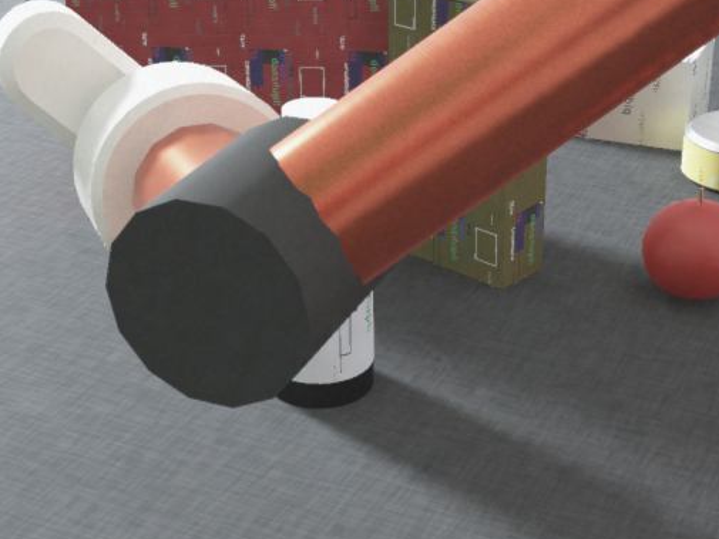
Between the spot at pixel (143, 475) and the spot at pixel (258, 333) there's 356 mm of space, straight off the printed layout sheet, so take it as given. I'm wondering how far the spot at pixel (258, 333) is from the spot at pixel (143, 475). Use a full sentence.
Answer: The Euclidean distance from the spot at pixel (143, 475) to the spot at pixel (258, 333) measures 356 mm.
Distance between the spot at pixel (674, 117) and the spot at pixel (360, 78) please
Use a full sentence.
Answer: The 3D distance between the spot at pixel (674, 117) and the spot at pixel (360, 78) comes to 270 mm.
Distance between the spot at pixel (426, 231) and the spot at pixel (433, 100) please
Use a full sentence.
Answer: The straight-line distance between the spot at pixel (426, 231) and the spot at pixel (433, 100) is 34 mm.
